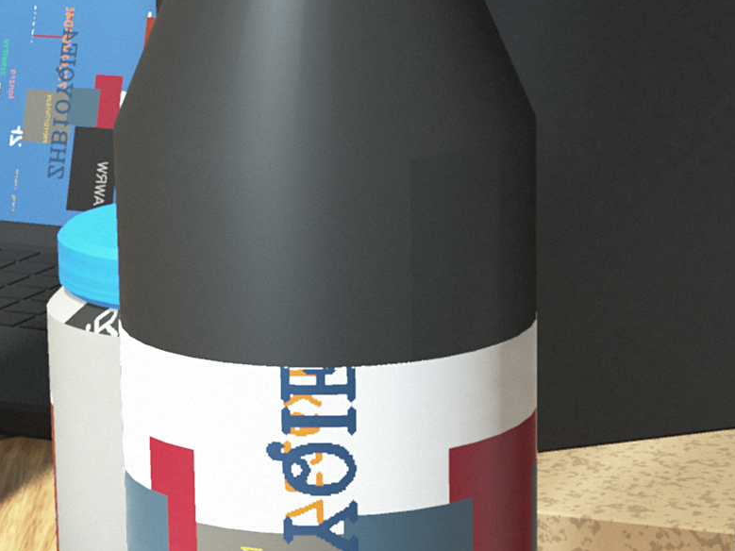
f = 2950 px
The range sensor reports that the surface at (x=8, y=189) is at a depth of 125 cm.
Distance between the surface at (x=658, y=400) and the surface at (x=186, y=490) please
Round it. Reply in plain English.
The direct distance between the surface at (x=658, y=400) and the surface at (x=186, y=490) works out to 18 cm.

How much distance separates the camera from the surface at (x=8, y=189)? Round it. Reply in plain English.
The surface at (x=8, y=189) has a depth from the camera of 125 cm.

